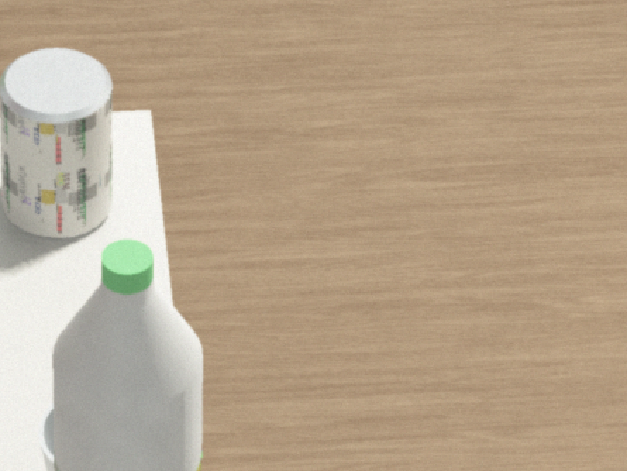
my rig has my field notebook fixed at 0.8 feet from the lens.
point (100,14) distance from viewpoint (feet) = 16.6
